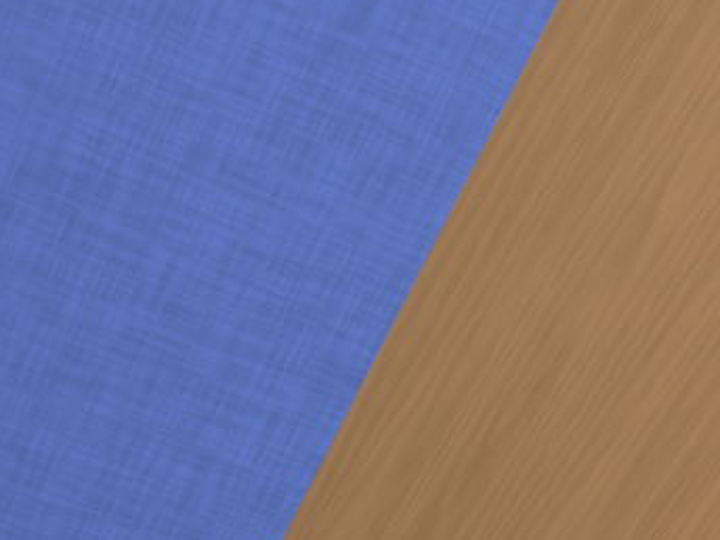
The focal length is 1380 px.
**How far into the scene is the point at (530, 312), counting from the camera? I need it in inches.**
13.5 inches

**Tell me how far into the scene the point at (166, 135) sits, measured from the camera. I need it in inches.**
12.5 inches

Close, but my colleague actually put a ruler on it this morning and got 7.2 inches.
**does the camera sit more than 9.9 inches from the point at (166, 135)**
No

